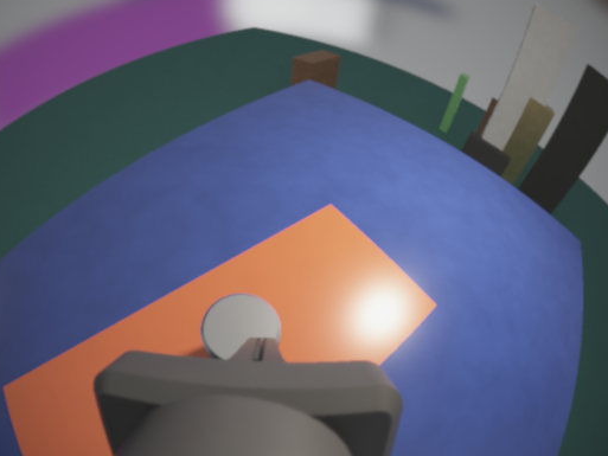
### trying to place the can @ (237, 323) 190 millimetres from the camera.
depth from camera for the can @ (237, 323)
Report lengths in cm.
around 24.7 centimeters

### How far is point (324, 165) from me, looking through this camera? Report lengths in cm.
around 58.8 centimeters

